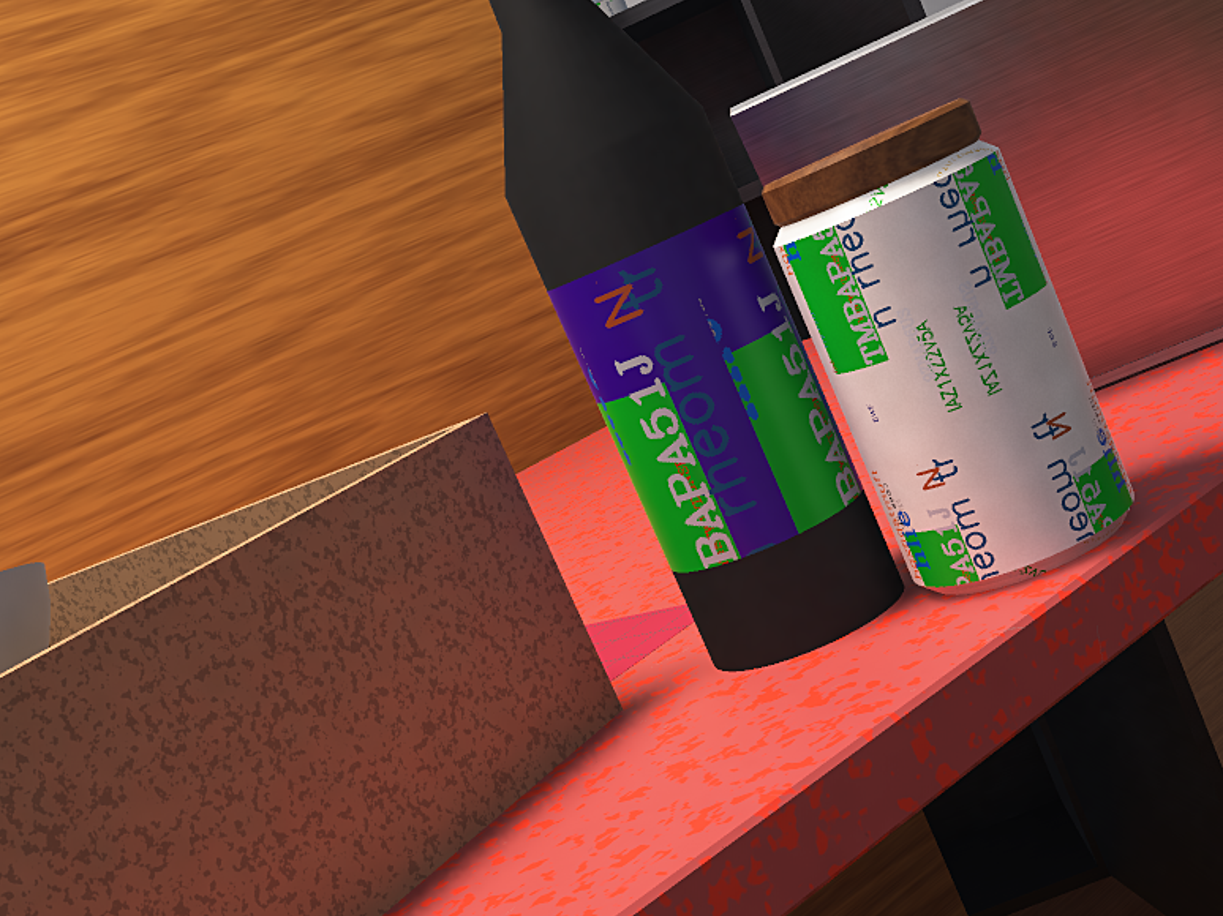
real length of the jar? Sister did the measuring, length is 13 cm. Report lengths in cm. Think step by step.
Physical size = 13.0 cm (as stated)
So the length is 13.0 cm.
